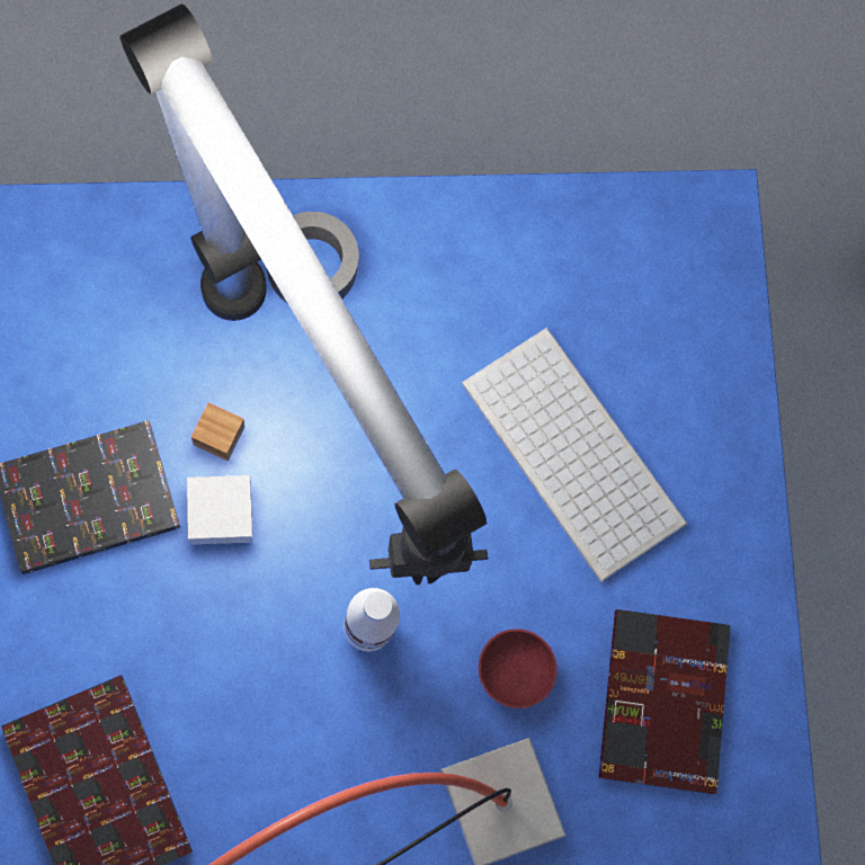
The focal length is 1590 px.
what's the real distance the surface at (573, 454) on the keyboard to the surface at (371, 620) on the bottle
39 centimeters.
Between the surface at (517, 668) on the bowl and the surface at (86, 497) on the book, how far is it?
57 centimeters.
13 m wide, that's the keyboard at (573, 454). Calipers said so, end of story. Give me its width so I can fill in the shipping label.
About 13 centimeters, going by the photo. Is 13 m a typo?
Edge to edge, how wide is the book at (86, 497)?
14 centimeters.
